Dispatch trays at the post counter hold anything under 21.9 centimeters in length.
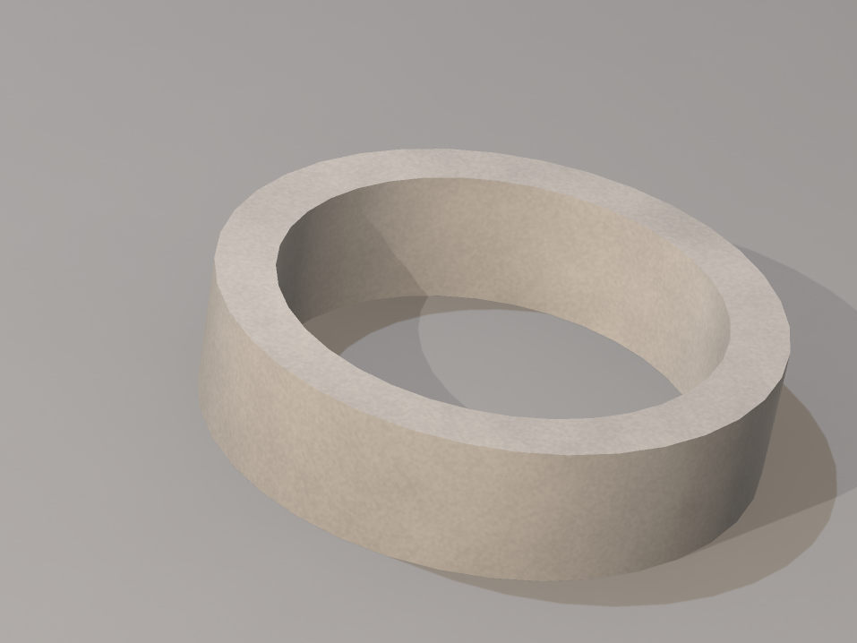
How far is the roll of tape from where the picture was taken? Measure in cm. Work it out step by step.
Actual size ≈ 9.4 cm
Opposite edges: (206, 317), (775, 412)
Size in pixels = √((775 − 206)² + (412 − 317)²) = 577 px
Focal length ≈ 3800 px
Distance from the camera = focal length × actual size ÷ size in pixels = 3800 × 9.4 ÷ 577 = 61.9 cm
